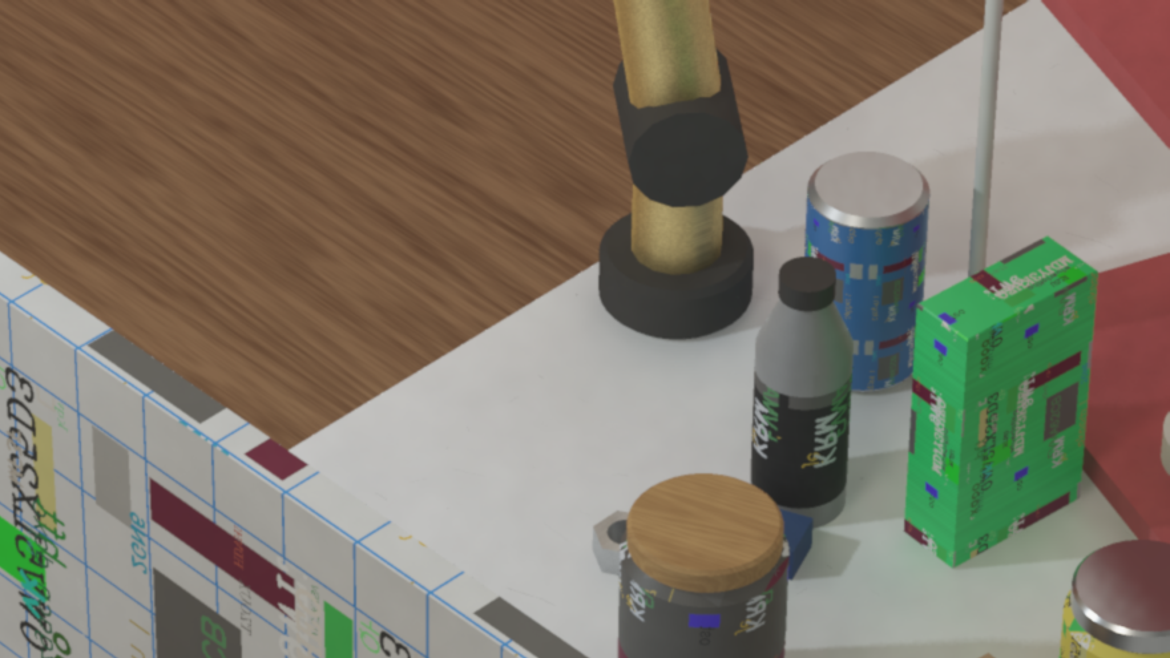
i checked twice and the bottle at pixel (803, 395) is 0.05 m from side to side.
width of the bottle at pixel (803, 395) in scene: 0.05 m
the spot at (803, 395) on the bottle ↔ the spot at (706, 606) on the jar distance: 0.19 m
